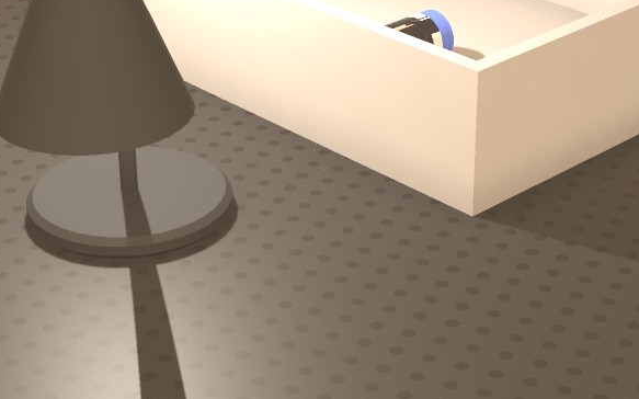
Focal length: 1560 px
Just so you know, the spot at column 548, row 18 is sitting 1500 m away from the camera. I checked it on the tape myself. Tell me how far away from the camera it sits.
It looks closer to 1539 mm, so I'd double-check that 1500 m.
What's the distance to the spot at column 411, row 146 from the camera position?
1217 mm
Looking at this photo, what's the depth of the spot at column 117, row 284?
1108 mm
